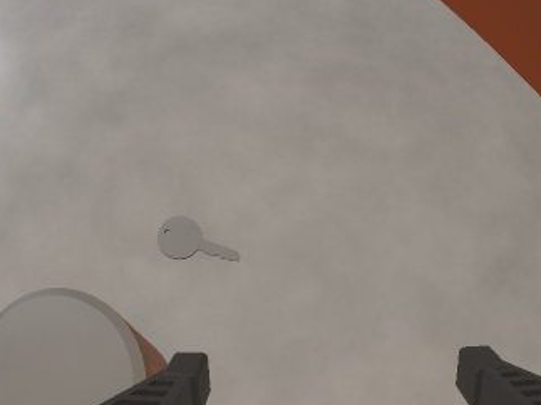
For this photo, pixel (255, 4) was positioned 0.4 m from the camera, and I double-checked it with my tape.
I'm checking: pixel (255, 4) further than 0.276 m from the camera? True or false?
true

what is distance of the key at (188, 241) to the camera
0.306 m

